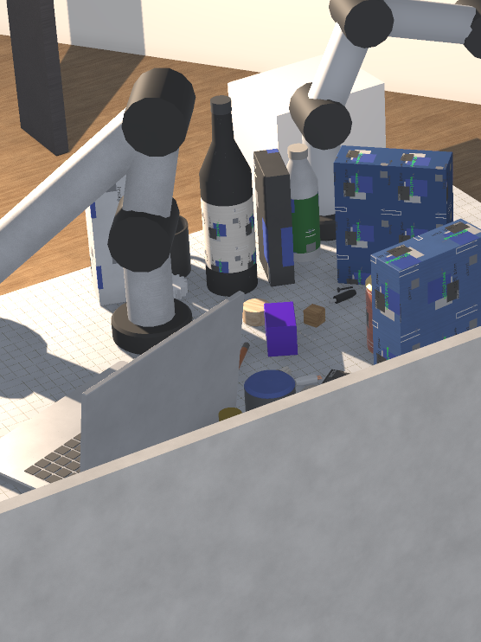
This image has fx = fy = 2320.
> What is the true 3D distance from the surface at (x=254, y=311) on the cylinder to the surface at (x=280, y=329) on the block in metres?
0.1 m
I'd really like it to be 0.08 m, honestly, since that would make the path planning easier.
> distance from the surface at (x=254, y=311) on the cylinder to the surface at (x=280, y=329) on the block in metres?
0.1 m
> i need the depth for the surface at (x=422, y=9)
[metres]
3.47 m
